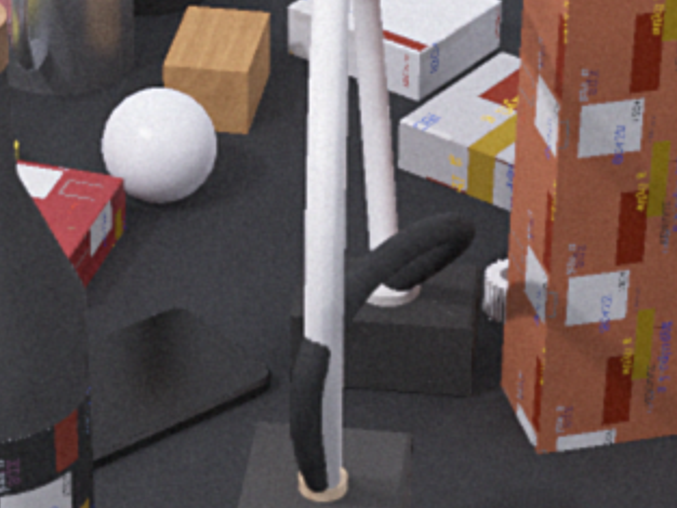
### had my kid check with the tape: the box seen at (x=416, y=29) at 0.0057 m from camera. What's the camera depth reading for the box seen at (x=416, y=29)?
0.0057 m can't be right. It looks like about 1.541 m.

